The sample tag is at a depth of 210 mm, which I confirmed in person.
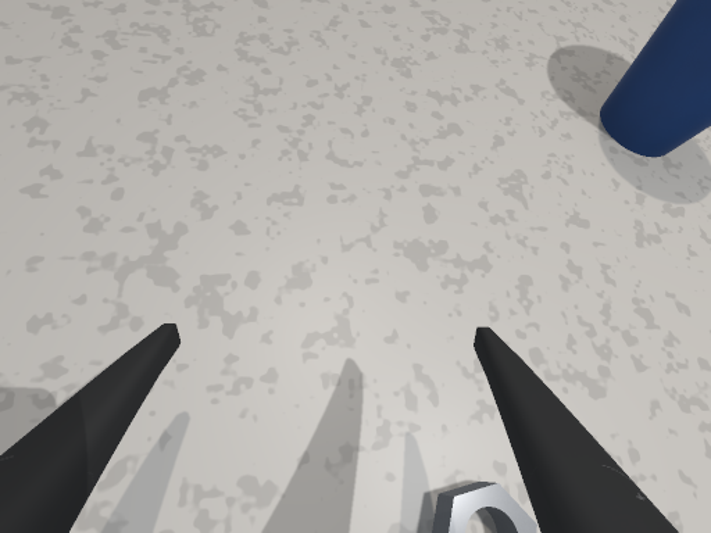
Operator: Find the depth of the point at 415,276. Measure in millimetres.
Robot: 203 mm
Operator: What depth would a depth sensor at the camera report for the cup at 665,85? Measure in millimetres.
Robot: 232 mm
